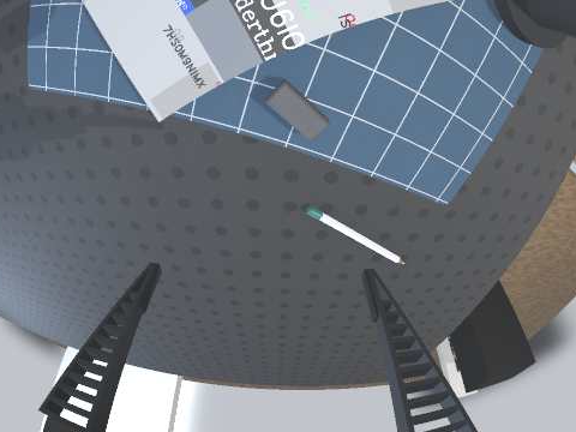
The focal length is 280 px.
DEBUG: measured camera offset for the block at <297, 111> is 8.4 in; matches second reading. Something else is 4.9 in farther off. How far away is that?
13.3 in.

